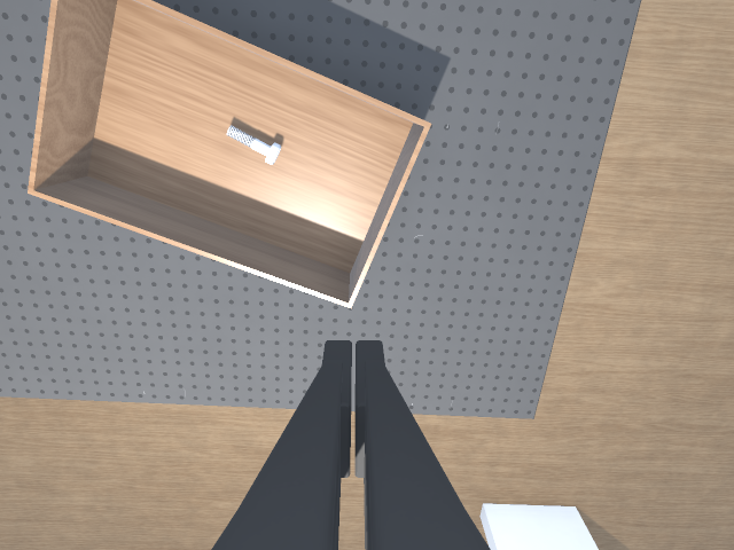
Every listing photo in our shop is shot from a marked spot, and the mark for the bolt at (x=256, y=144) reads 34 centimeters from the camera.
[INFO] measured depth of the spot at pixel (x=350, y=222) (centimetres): 37.8
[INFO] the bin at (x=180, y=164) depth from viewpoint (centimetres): 35.7
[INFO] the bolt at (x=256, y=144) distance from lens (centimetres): 34
